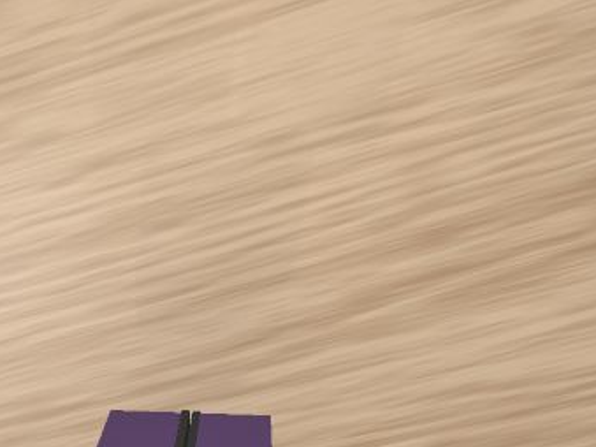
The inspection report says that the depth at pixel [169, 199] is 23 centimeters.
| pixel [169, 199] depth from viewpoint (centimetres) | 23 |
